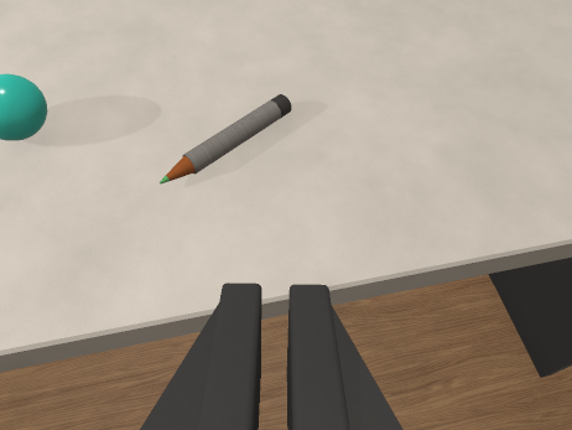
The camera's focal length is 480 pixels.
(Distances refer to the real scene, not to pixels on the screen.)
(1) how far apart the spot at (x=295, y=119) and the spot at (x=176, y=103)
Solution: 0.087 m.
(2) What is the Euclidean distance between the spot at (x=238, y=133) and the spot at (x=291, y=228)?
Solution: 0.074 m.
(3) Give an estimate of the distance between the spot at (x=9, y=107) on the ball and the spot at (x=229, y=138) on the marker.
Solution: 0.135 m.
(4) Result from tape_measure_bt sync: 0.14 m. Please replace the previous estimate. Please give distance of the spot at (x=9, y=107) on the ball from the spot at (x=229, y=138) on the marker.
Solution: 0.14 m.
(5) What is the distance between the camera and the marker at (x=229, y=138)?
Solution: 0.321 m.
